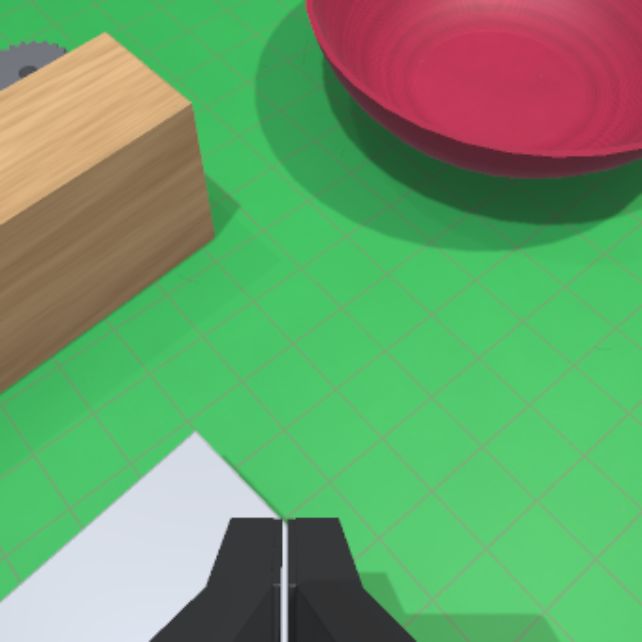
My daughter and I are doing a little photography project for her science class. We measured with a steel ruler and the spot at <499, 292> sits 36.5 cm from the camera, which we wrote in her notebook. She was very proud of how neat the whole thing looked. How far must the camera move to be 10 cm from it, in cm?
That would be 26.5 cm.
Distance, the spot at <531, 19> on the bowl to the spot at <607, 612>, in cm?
I get 33.8 cm.
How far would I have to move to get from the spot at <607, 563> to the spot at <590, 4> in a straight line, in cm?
Straight line: 32.1 cm.
